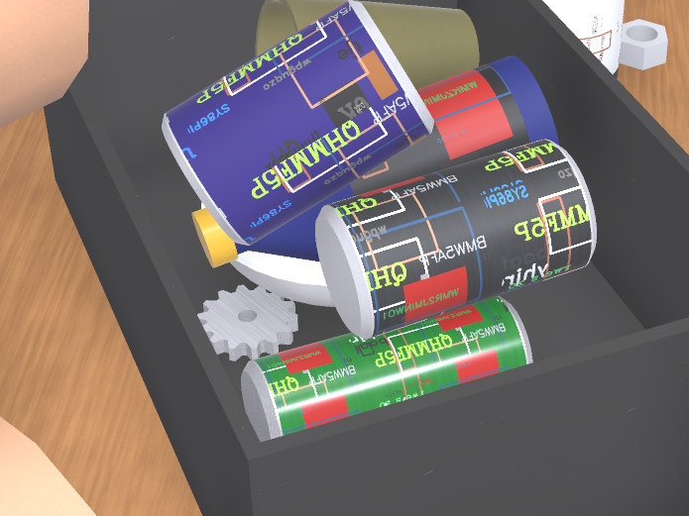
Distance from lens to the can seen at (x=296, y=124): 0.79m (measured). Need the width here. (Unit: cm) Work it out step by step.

Depth = 79.0 cm (as stated)
Endpoints: (254, 58), (336, 191)
Apparent size = √((336 - 254)² + (191 - 58)²) = 156 px
Focal length ≈ 1700 px
Actual size = depth × apparent size / focal length = 79.0 × 156 / 1700 = 7.2 cm
